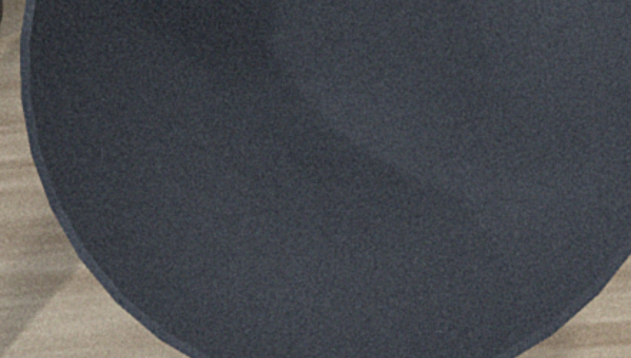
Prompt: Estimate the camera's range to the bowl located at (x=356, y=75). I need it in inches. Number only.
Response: 10.7

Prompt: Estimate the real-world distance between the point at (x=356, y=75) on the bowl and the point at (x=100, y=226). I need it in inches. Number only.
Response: 3.6

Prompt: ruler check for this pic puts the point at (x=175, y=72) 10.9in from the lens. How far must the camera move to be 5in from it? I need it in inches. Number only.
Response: 5.9

